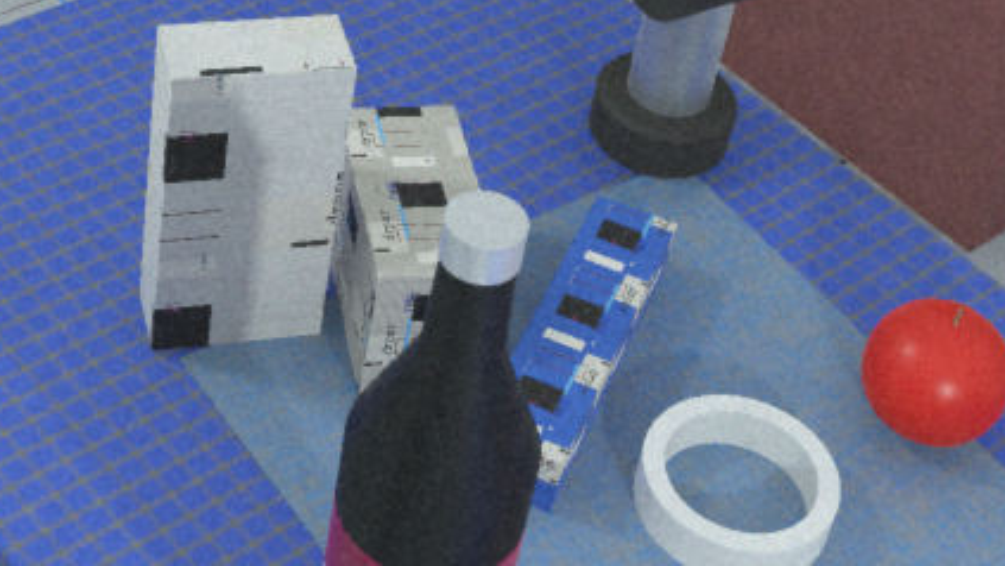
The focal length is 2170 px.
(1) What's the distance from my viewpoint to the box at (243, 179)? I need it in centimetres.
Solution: 103.6
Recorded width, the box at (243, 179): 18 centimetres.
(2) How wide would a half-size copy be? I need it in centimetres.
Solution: 9
